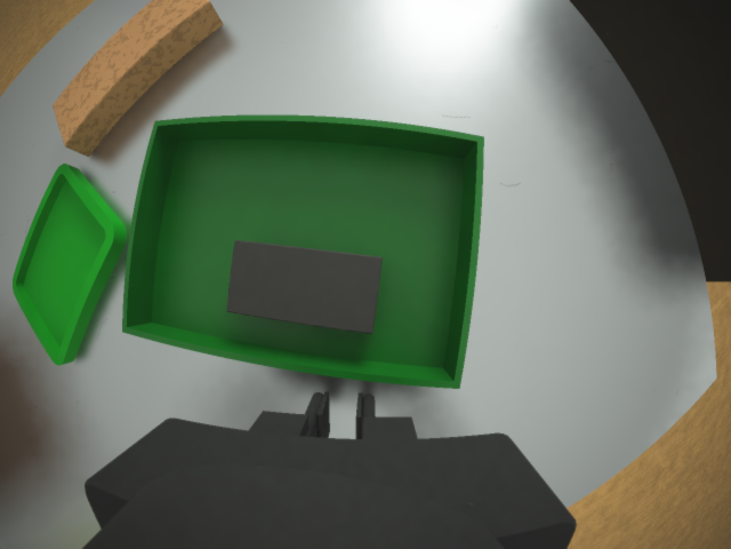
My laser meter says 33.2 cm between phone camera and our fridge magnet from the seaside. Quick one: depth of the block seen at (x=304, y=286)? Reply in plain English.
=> Somewhere near 12.7 cm.
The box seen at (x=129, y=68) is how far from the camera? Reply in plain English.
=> It's about 12.7 cm away.
